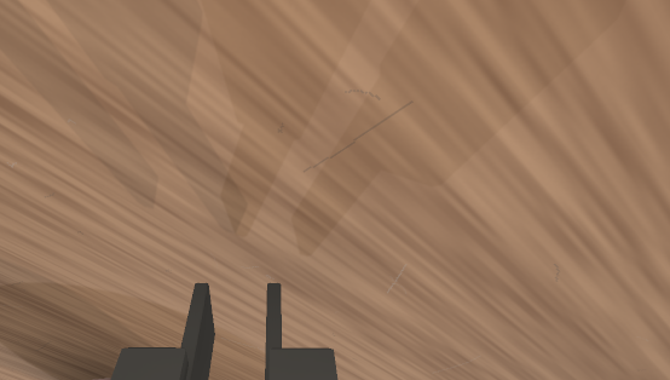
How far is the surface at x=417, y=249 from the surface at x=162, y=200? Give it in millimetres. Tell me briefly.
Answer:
70mm or so.
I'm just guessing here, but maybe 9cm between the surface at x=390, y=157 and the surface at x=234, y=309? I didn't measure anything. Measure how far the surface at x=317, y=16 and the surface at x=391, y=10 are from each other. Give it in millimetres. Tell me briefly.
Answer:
I get 12mm.
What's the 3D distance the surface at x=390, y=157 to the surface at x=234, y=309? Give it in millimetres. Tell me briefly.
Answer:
Estimated: 91mm.
